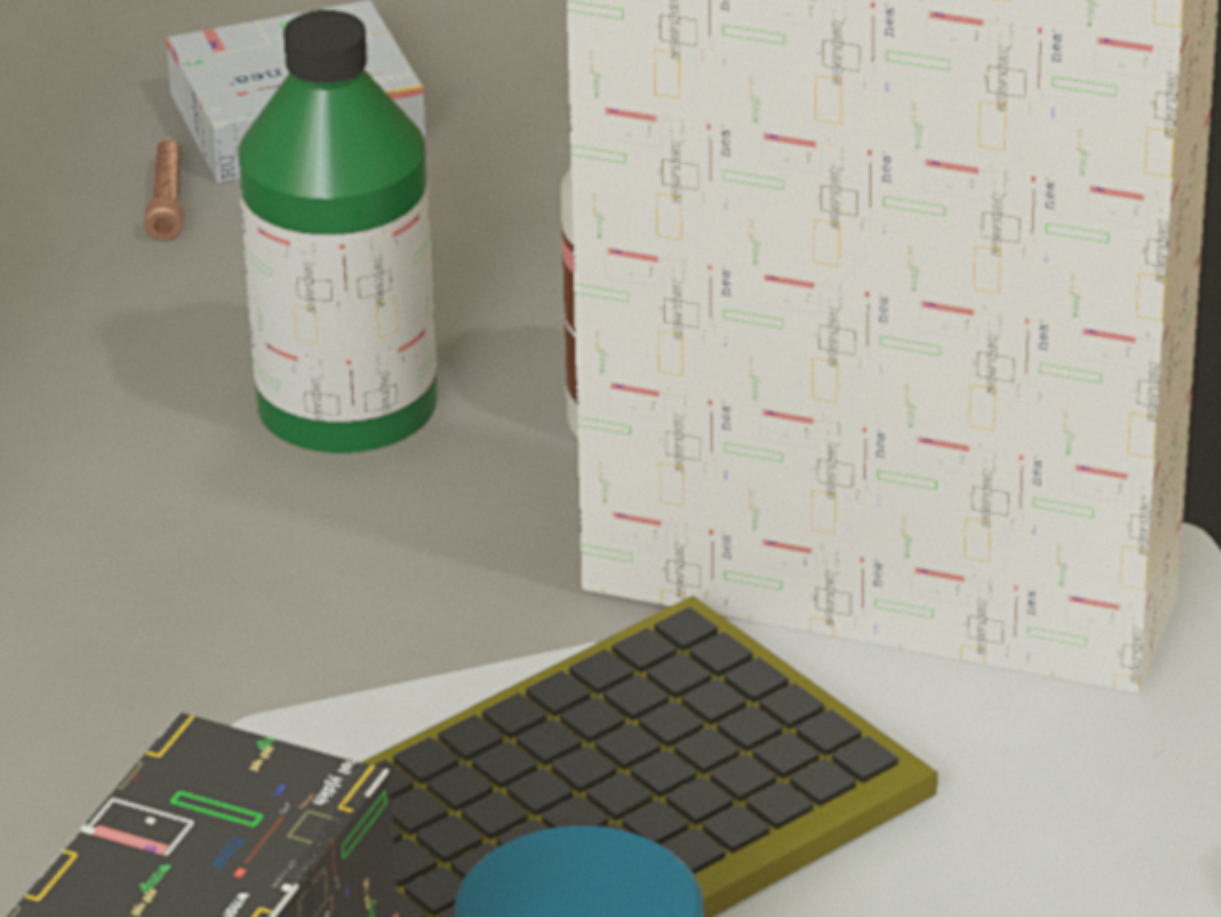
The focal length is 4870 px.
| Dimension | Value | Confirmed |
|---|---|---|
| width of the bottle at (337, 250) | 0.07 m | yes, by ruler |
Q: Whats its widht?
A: 0.07 m.
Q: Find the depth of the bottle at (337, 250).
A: 1.85 m.
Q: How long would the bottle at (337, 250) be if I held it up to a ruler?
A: 0.18 m.
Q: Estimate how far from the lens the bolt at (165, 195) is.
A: 2.03 m.
